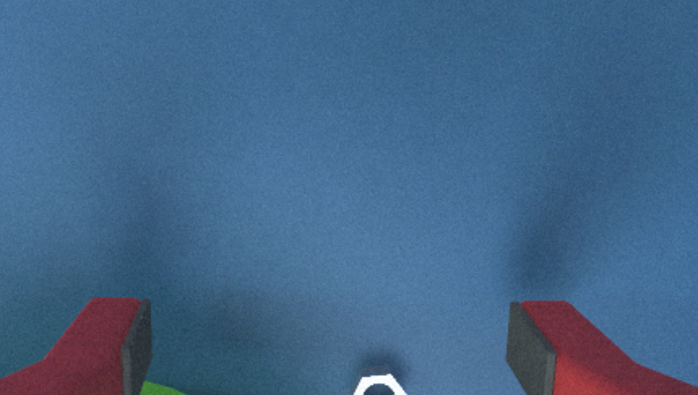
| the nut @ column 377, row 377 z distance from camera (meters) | 0.18 |
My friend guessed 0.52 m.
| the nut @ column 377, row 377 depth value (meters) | 0.18 |
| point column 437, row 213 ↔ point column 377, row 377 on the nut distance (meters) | 0.034 |
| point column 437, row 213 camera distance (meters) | 0.178 |
